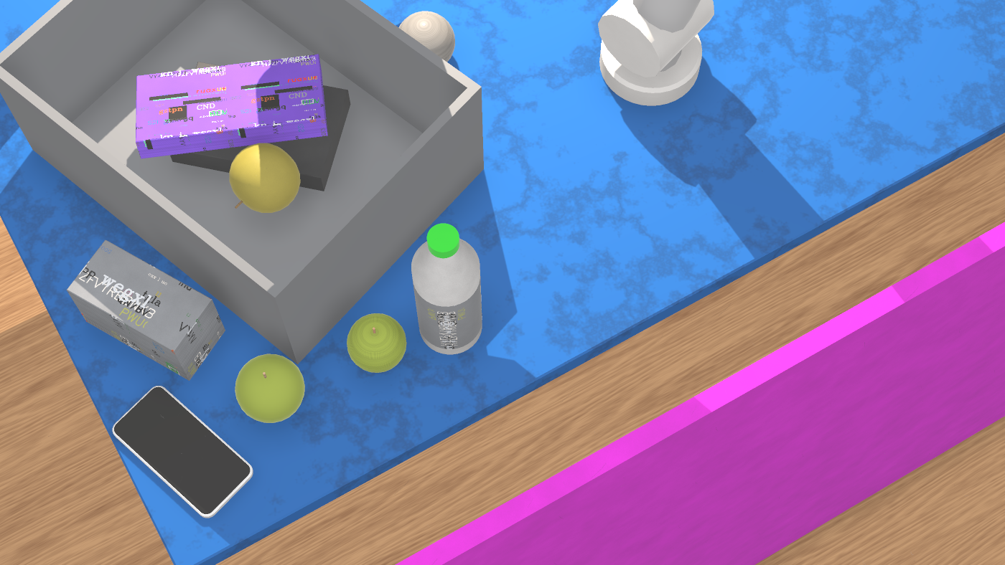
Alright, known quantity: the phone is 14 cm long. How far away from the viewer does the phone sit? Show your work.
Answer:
Real size ≈ 14.0 cm (given)
Edge pixels: (133, 405), (232, 496)
Size in the image = √((232 − 133)² + (496 − 405)²) = 134 px
Focal length ≈ 1530 px
Depth = focal length × real size ÷ size in the image = 1530 × 14.0 ÷ 134 = 159.9 cm
